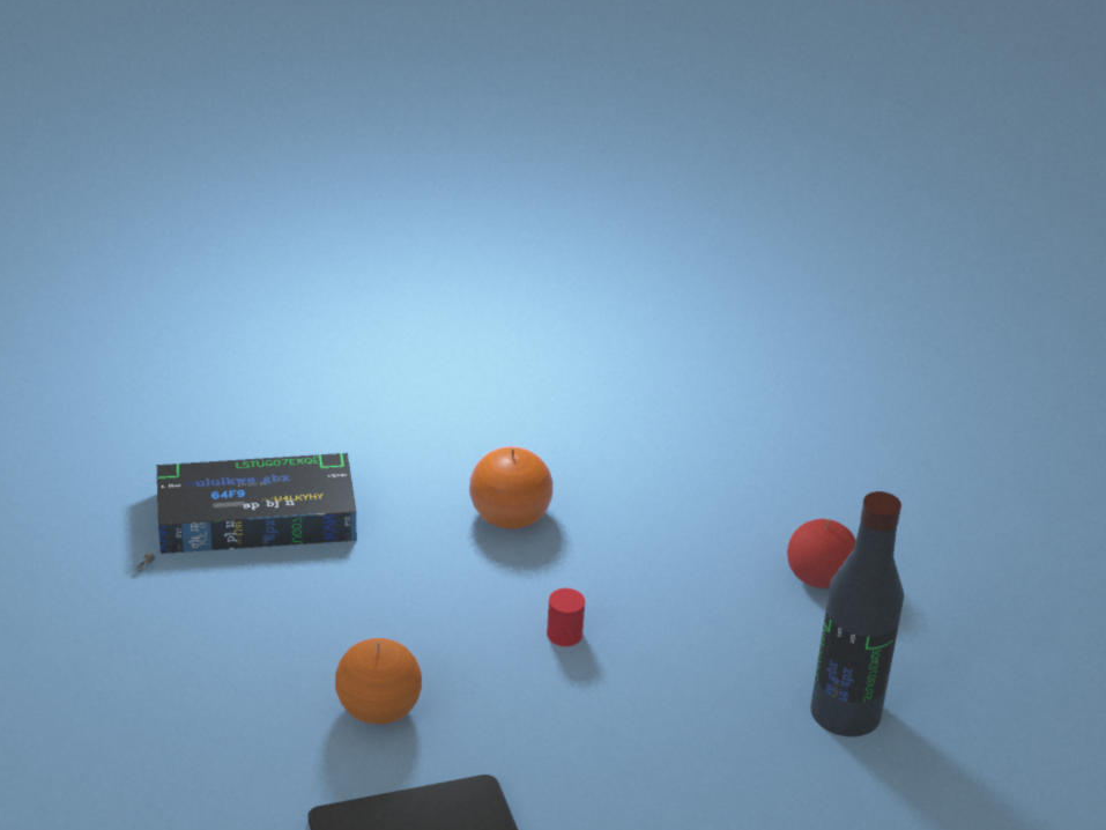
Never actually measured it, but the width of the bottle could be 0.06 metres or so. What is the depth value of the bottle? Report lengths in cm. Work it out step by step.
Actual size ≈ 5.8 cm
Edges: (827, 607), (899, 619)
Size in the image = √((899 - 827)² + (619 - 607)²) = 73 px
Focal length ≈ 2180 px
Depth = focal length × actual size / size in the image = 2180 × 5.8 / 73 = 173.2 cm
